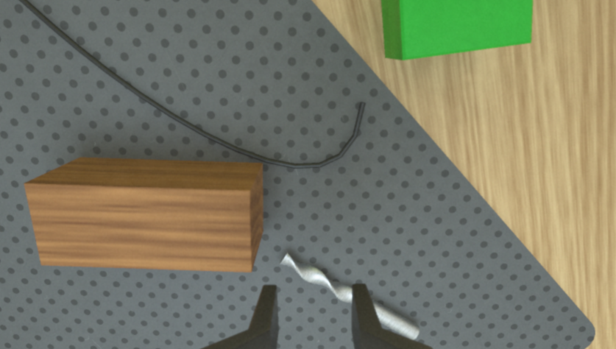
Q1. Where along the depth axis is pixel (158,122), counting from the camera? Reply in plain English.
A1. It's roughly 236mm from the lens.

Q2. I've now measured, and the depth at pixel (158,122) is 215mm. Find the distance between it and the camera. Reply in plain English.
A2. The depth is 215mm.

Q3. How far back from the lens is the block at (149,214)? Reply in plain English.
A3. 182mm.

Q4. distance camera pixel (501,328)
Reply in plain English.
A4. 253mm.

